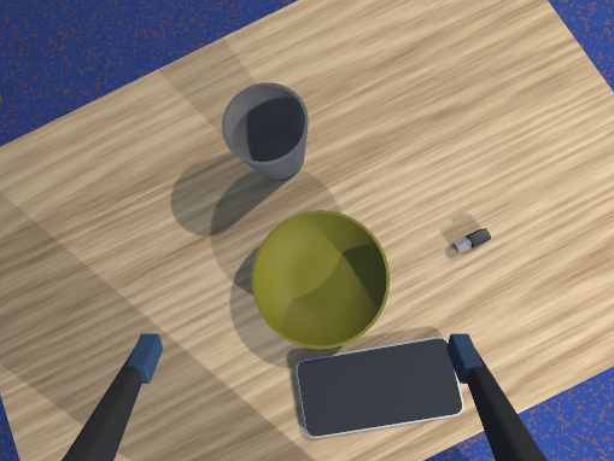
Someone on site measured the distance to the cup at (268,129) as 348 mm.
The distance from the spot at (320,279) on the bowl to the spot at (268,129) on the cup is 133 mm.
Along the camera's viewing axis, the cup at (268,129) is 348 mm out.
